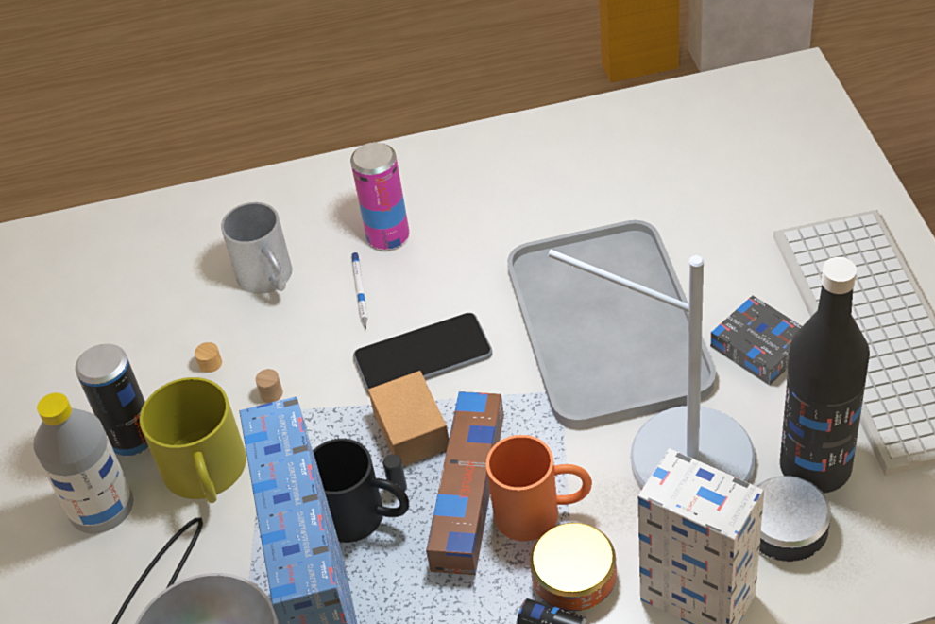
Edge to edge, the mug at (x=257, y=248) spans 0.06 meters.
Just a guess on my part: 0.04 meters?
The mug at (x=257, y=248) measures 0.06 meters across.
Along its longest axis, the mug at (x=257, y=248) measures 0.11 meters.
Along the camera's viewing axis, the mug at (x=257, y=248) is 1.76 meters out.
